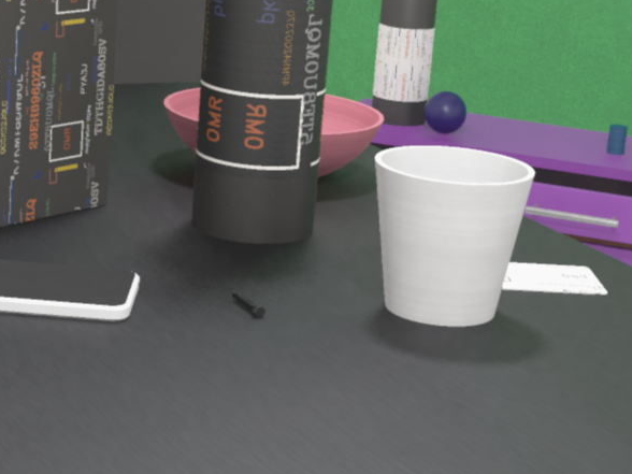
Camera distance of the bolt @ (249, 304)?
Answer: 105 cm.
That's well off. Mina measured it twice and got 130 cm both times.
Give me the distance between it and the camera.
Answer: 130 cm.
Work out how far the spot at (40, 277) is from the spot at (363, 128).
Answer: 48 cm.
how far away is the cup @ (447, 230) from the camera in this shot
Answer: 128 cm.
